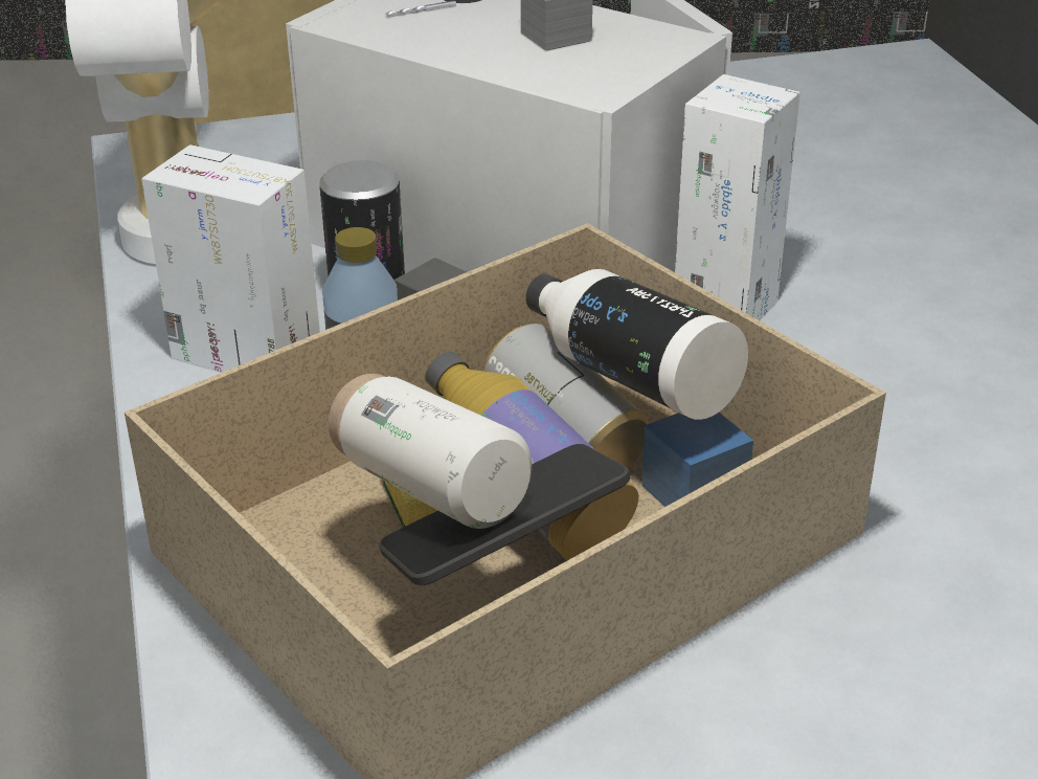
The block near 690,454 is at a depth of 106 centimetres.
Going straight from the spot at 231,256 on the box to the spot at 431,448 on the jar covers 34 centimetres.
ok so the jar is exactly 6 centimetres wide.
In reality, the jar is 6 centimetres wide.
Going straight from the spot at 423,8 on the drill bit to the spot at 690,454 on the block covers 49 centimetres.
